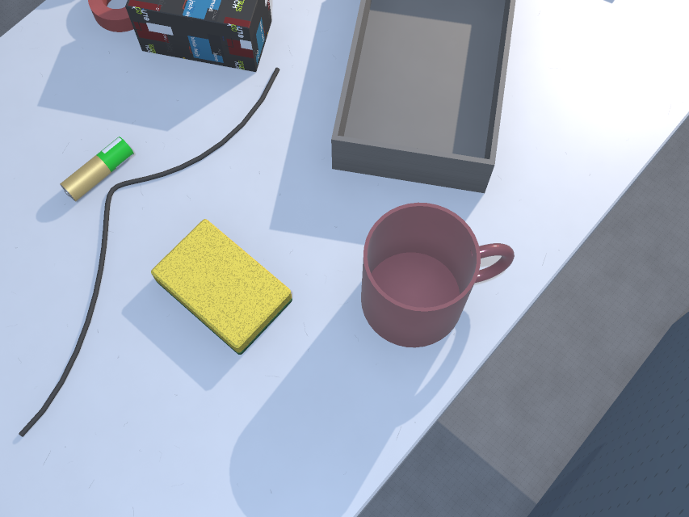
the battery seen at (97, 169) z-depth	0.755m
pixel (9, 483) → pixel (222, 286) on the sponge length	0.235m
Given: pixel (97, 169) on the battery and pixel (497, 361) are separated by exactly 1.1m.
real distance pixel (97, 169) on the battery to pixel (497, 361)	1.1m
